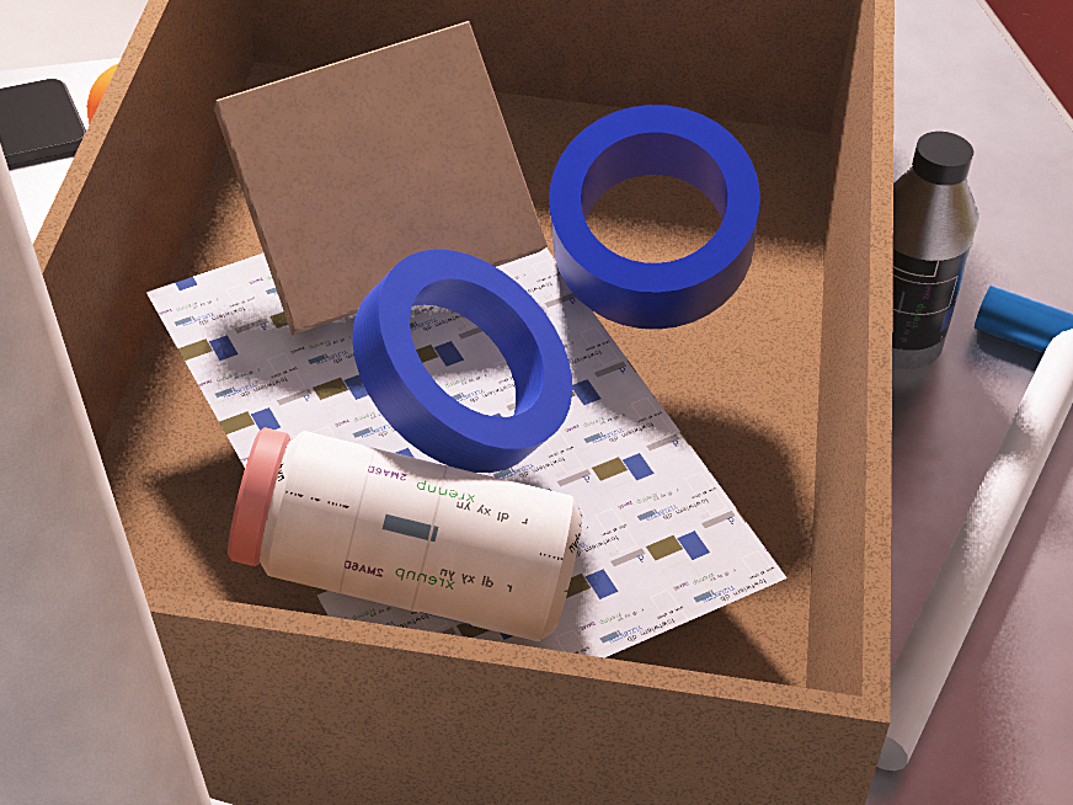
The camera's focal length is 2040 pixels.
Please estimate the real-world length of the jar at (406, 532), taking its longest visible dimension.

15.3 cm

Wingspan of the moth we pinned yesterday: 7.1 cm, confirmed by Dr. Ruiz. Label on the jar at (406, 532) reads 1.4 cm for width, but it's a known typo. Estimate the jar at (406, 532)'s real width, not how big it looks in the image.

6.7 cm

